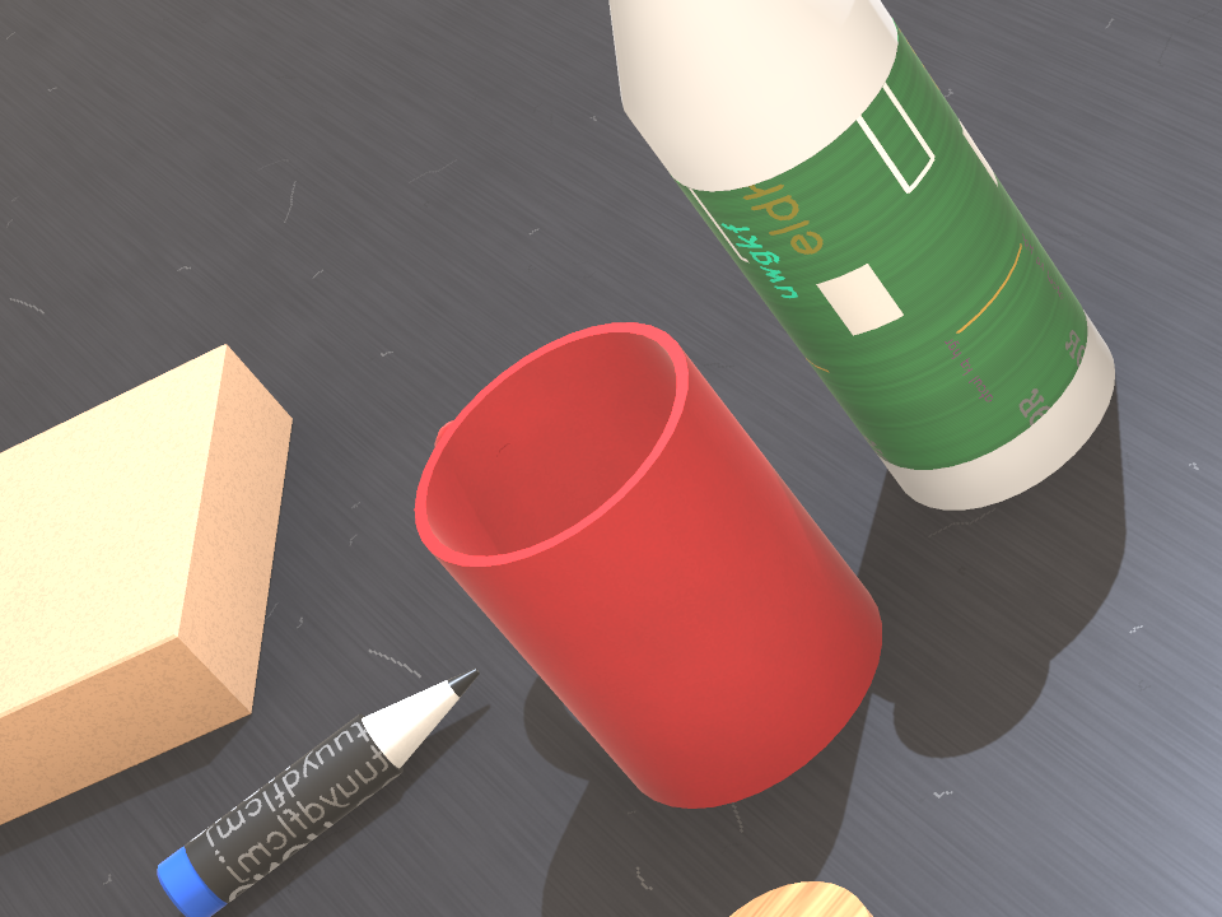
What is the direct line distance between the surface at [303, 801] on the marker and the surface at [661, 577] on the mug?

5.9 inches

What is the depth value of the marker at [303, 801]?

33 inches

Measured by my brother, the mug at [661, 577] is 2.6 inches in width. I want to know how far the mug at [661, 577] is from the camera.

27.4 inches

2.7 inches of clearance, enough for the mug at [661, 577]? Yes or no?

yes

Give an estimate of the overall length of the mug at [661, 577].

4.2 inches

